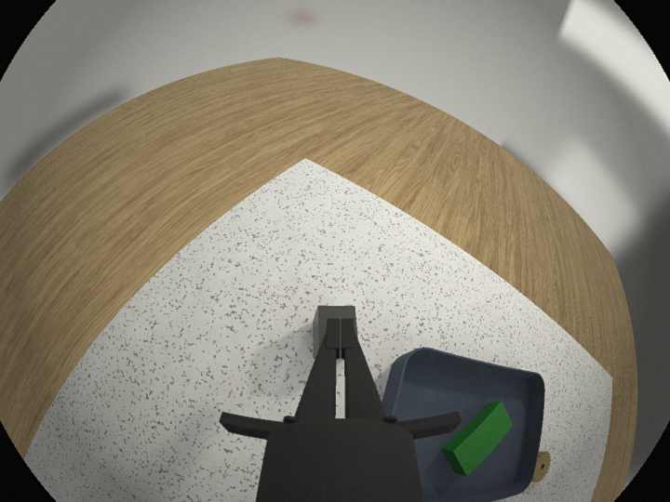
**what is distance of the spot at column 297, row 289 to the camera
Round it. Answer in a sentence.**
It's about 23 cm away.

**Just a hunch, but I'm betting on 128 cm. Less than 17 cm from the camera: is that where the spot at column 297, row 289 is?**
no

